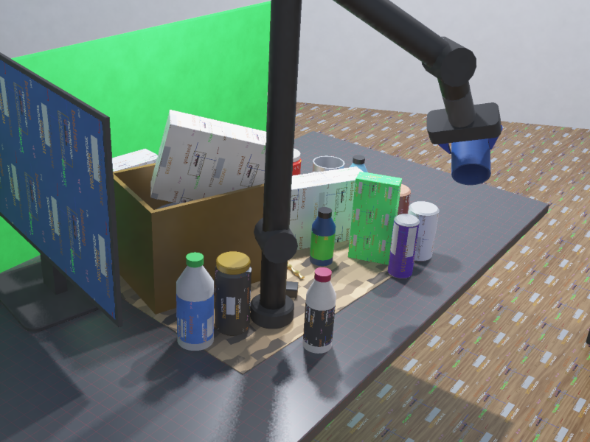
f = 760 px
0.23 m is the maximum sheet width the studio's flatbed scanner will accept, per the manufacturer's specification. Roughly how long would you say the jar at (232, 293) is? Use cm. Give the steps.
Distance from the camera ≈ 140.1 cm
Edge pixels: (233, 251), (233, 335)
Size in pixels = 335 - 251 = 84 px
True size = distance from the camera * size in pixels / focal length = 140.1 * 84 / 760 = 15.5 cm
